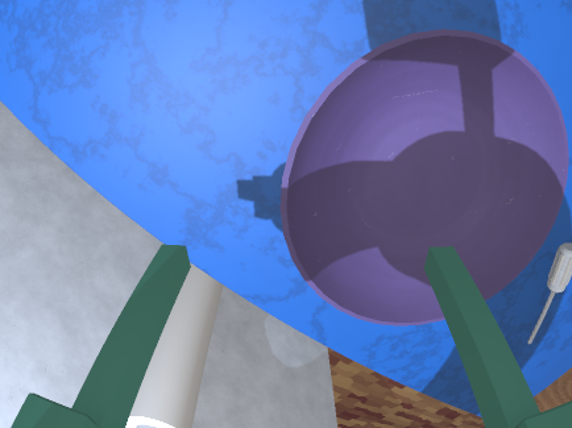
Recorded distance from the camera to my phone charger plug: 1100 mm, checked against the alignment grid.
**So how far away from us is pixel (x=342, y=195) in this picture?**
190 mm

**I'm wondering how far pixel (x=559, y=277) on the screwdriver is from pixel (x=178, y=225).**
321 mm

